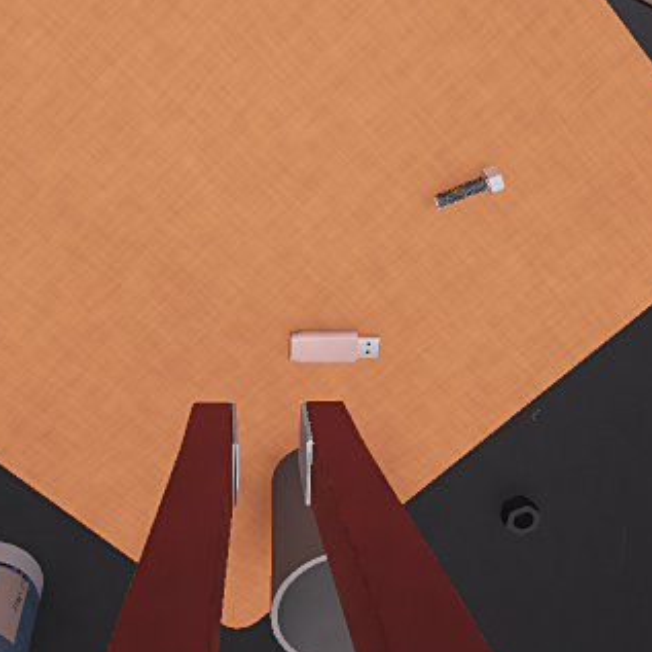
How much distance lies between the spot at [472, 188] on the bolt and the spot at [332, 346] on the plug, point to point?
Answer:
Approximately 10.8 centimetres
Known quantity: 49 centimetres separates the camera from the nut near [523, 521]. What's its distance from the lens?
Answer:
49 centimetres
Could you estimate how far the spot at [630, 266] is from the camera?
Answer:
Approximately 43 centimetres
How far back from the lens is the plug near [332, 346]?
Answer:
Approximately 41.1 centimetres
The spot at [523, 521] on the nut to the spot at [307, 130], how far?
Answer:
Approximately 27.6 centimetres
